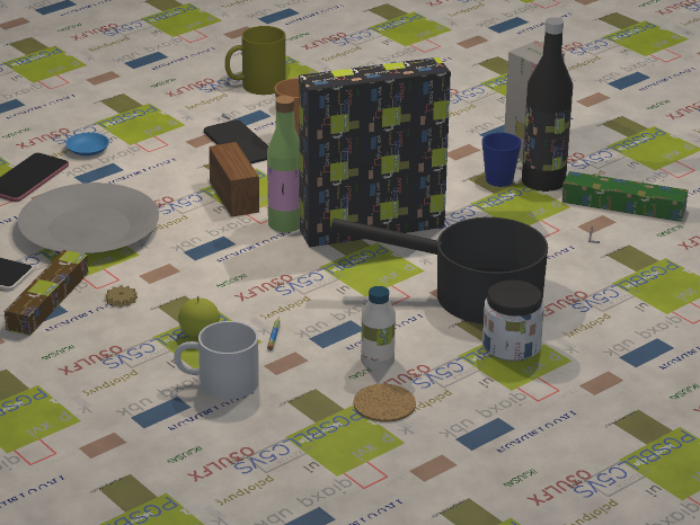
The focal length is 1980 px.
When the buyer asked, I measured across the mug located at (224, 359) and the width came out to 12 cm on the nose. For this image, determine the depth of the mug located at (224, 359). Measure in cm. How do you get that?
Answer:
Physical size = 12.0 cm (your figure)
Endpoints: (175, 359), (257, 359)
Apparent size = 257 - 175 = 82 px
Depth = focal length * physical size / apparent size = 1980 * 12.0 / 82 = 289.8 cm
